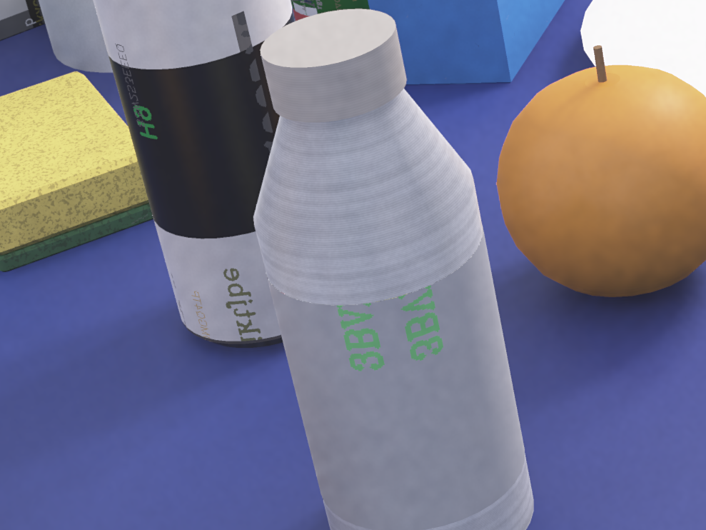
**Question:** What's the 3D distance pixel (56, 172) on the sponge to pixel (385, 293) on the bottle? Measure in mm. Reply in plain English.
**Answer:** Looks like 250 millimeters.

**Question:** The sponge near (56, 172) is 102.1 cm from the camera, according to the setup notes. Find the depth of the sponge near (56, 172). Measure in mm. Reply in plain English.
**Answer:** That's given as 1021 millimeters.

